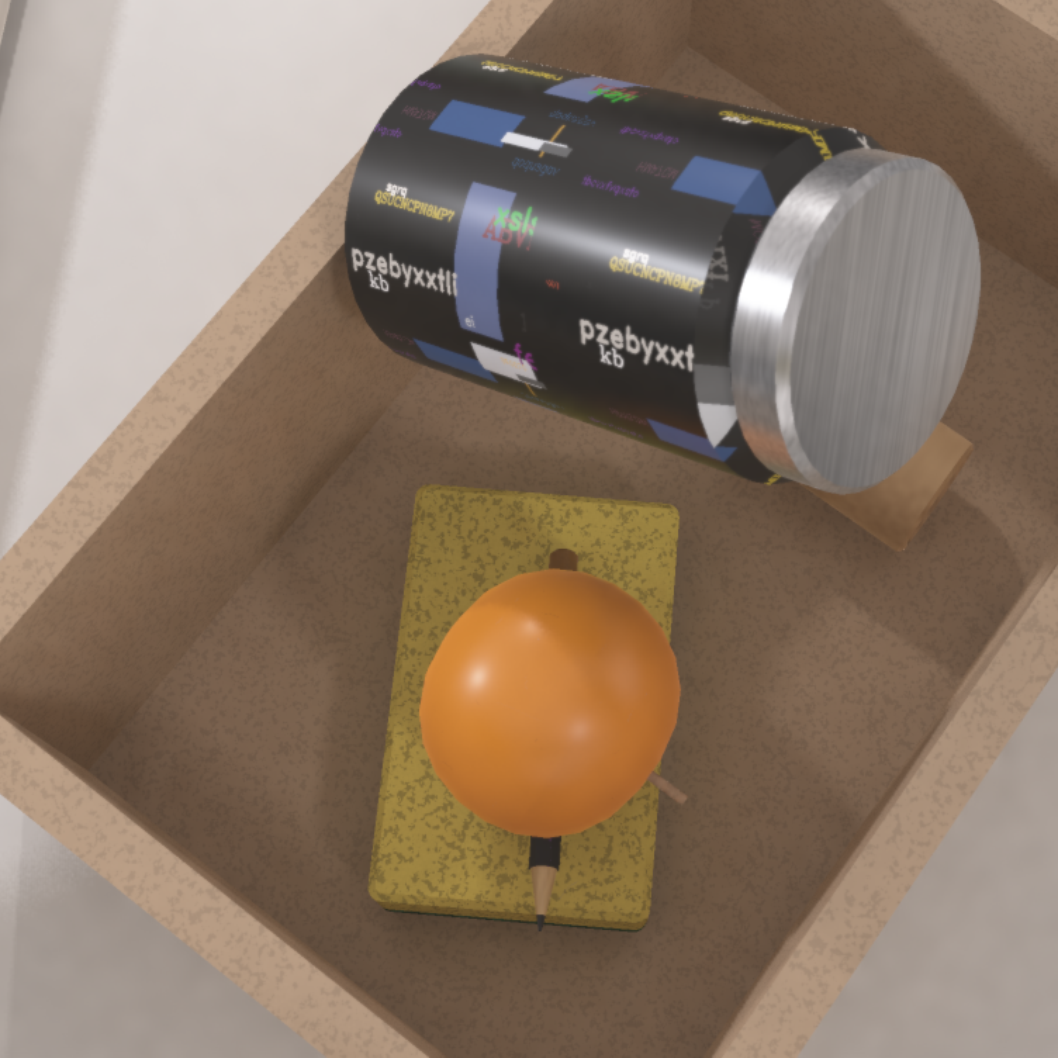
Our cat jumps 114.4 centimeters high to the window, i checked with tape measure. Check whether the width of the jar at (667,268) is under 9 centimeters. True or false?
true
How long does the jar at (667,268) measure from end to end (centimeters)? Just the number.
14.2
